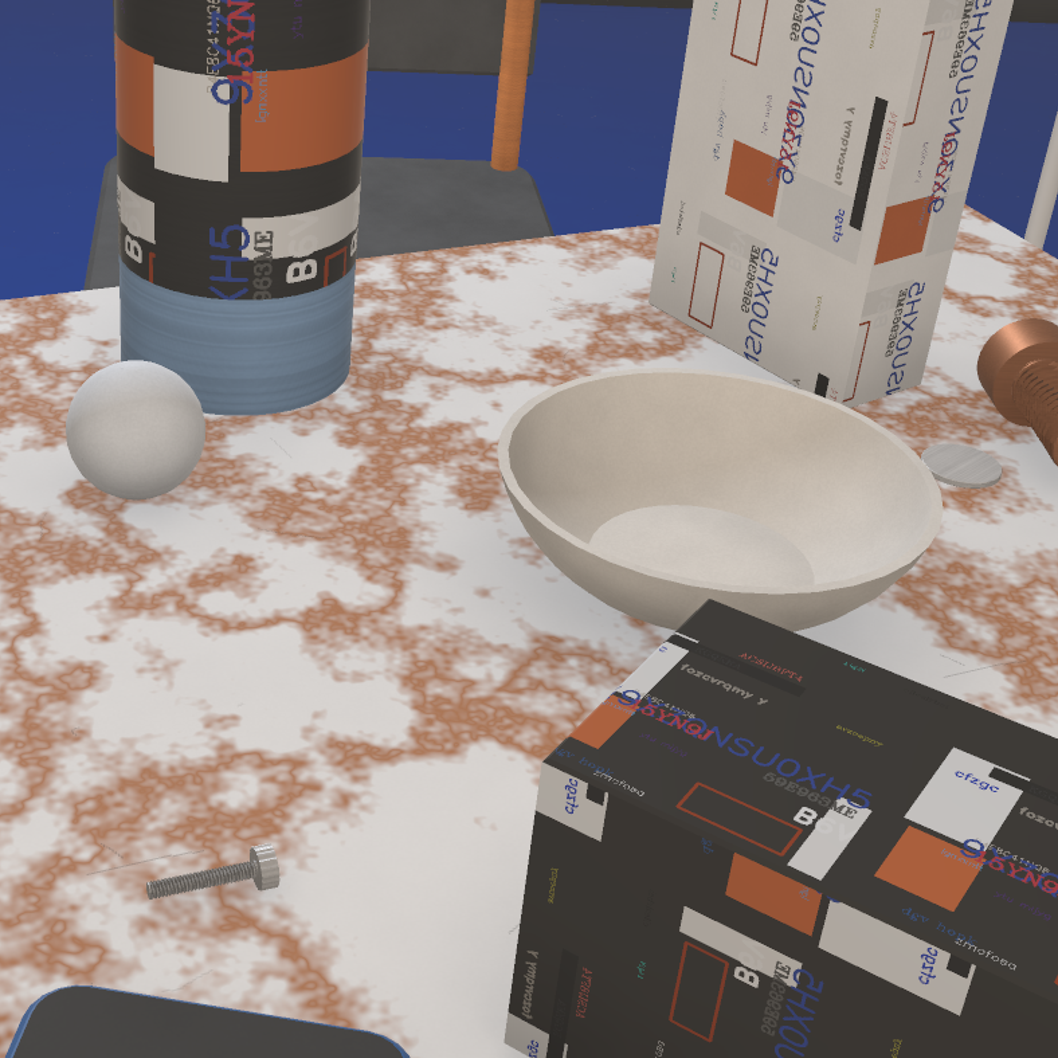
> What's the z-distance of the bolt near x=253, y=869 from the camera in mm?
397 mm
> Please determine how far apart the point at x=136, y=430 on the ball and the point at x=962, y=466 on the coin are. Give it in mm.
258 mm
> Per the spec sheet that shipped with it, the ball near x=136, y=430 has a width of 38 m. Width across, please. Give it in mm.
That 38 m doesn't fit this picture. I'd estimate 38 mm.
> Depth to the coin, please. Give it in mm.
575 mm
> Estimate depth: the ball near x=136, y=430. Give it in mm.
508 mm
